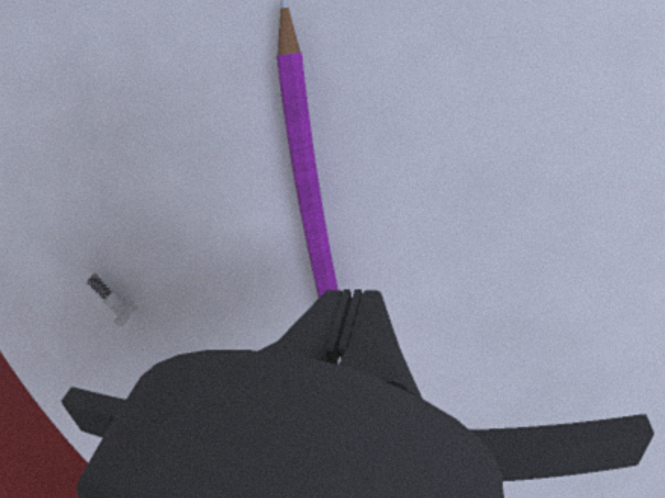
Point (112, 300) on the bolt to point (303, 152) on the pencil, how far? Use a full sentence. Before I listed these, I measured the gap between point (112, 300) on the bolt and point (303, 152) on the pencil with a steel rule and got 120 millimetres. The direct distance between point (112, 300) on the bolt and point (303, 152) on the pencil works out to 120 millimetres.
